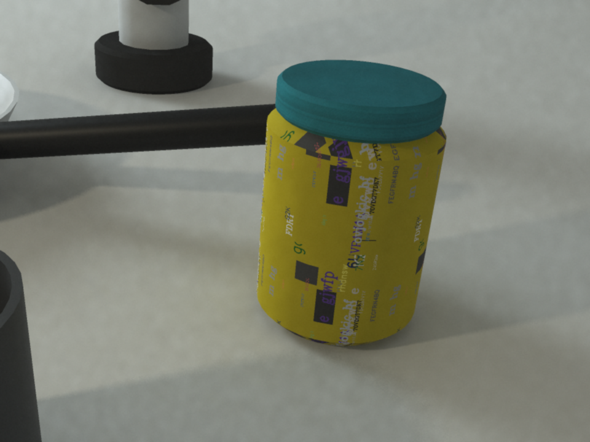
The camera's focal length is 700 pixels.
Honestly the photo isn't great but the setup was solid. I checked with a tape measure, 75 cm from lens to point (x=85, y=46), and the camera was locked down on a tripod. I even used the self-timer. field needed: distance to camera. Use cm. 75
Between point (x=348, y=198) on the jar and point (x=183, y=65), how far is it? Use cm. 38
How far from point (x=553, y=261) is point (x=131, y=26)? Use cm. 41
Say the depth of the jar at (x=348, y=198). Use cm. 28
